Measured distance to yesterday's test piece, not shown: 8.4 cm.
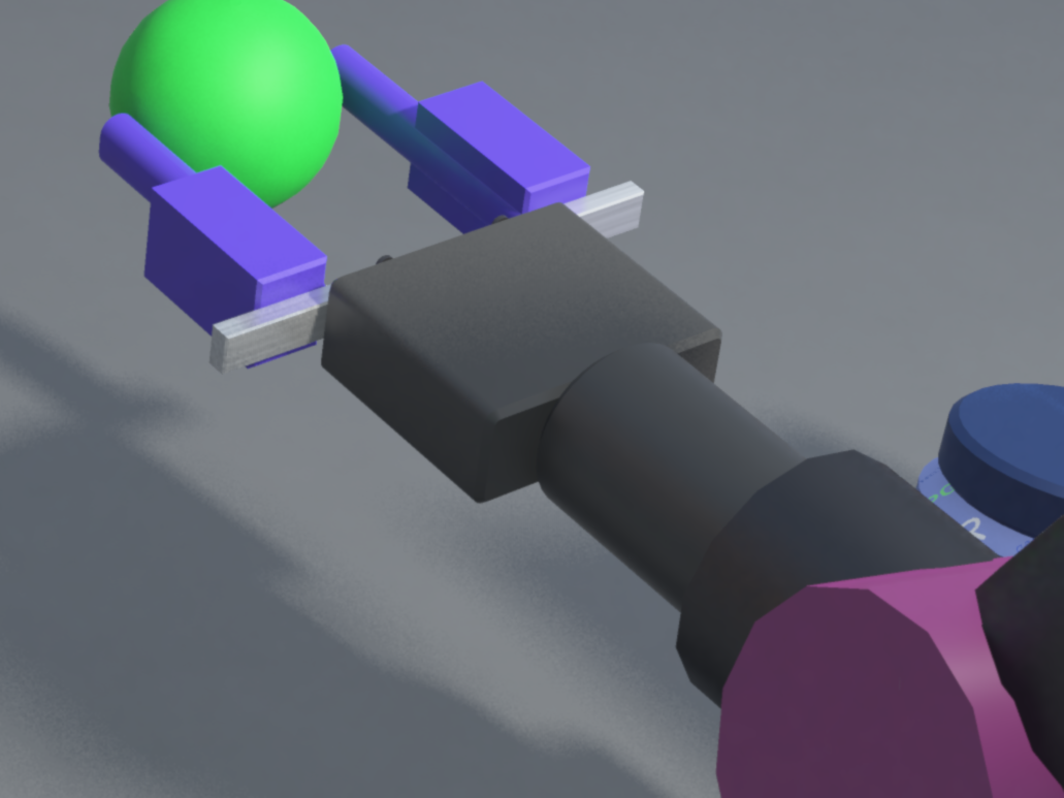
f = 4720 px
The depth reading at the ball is 112.3 cm.
